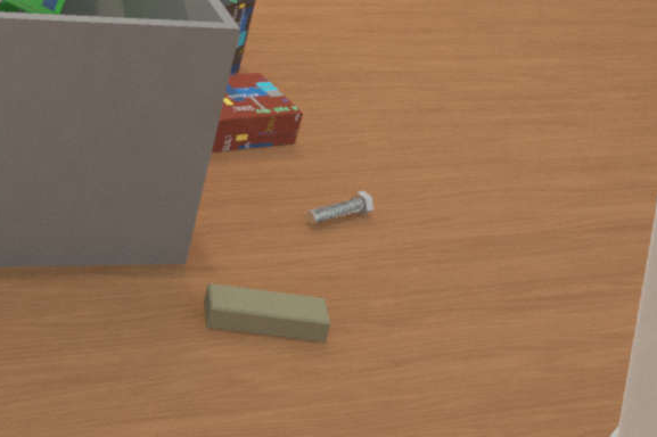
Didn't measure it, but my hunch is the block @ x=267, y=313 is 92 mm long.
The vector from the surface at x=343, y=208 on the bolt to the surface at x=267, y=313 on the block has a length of 164 mm.
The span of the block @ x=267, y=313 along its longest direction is 78 mm.
